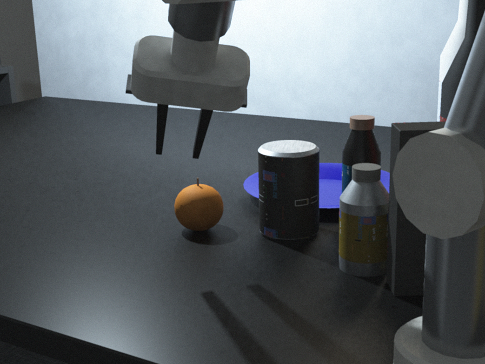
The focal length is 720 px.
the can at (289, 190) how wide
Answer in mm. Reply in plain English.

Somewhere near 72 millimeters.

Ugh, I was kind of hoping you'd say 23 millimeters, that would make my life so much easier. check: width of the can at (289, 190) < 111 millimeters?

yep

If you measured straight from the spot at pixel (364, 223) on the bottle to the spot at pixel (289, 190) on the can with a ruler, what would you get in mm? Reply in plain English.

Straight line: 127 millimeters.

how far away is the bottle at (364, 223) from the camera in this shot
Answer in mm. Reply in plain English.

It's about 750 millimeters away.

